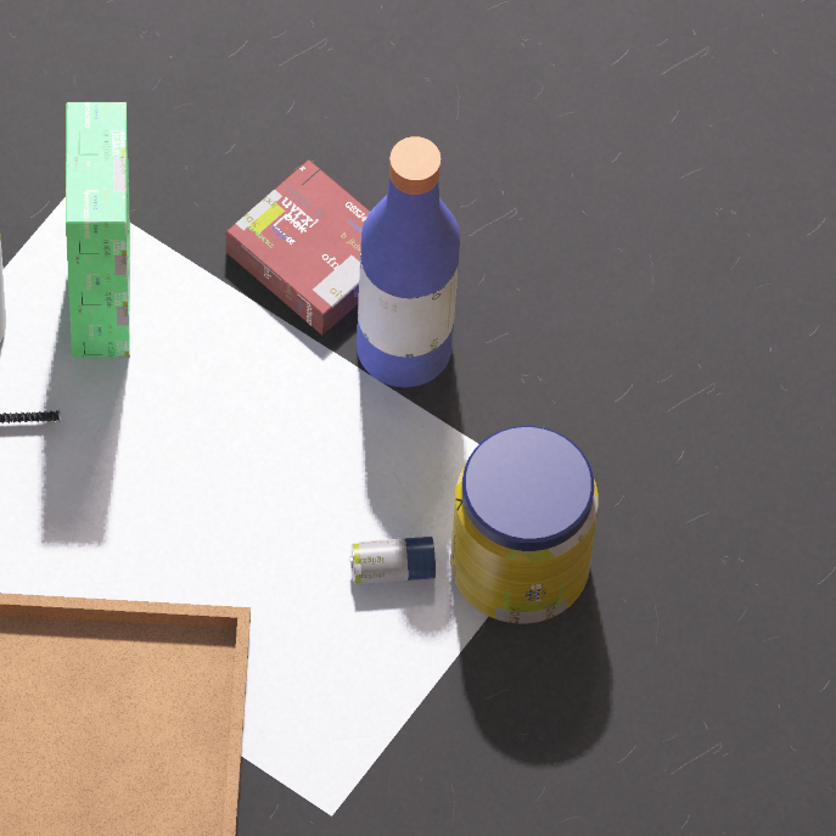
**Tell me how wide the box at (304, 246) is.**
0.08 m.

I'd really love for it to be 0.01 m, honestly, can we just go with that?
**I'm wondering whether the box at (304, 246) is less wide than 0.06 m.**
Nope.

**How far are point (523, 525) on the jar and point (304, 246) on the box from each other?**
0.28 m.

